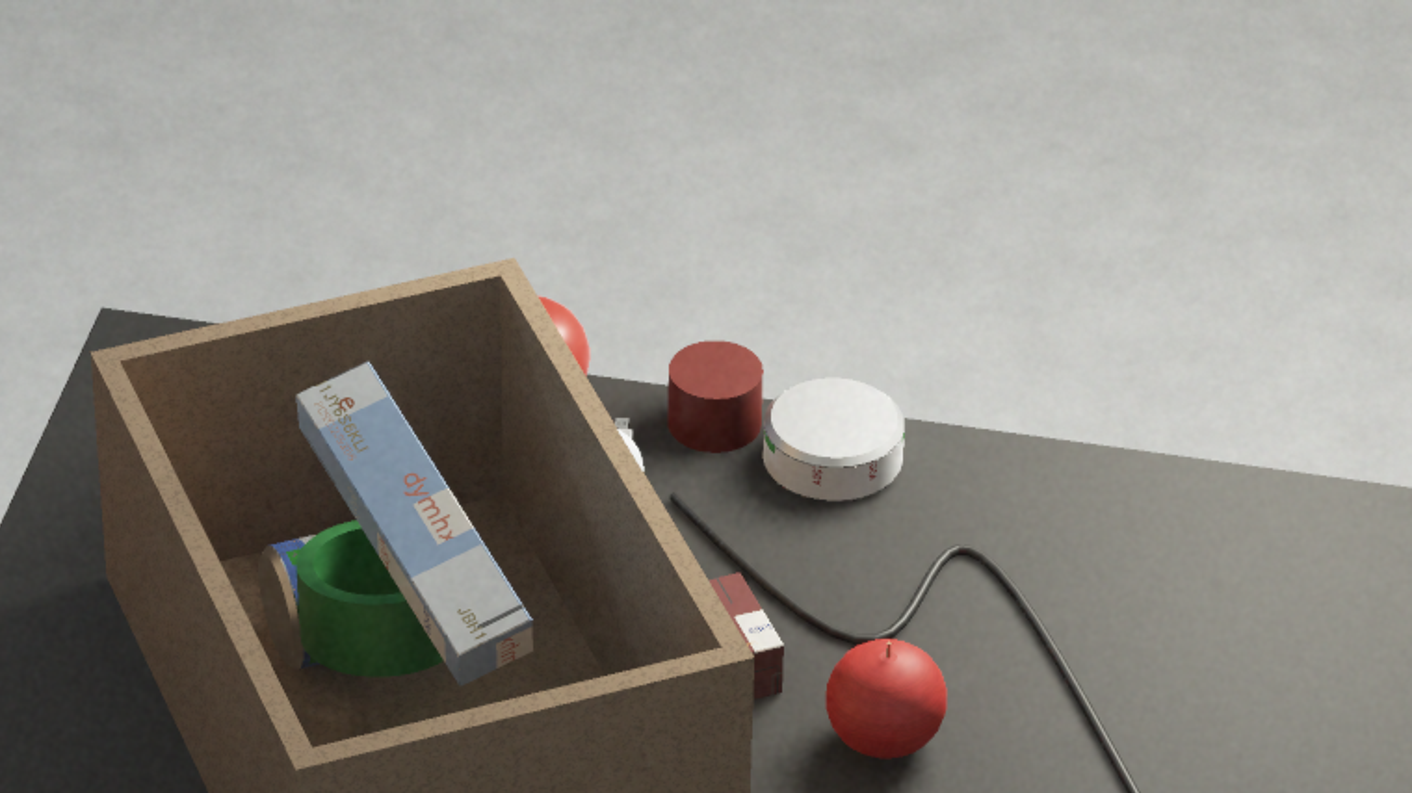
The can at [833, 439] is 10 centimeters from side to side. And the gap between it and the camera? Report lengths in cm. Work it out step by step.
True span ~ 10.0 cm (as stated)
Edge pixels: (764, 440), (902, 440)
Span in the image = 902 - 764 = 138 px
Focal length ~ 5480 px
Depth = focal length * true span / span in the image = 5480 * 10.0 / 138 = 397.1 cm
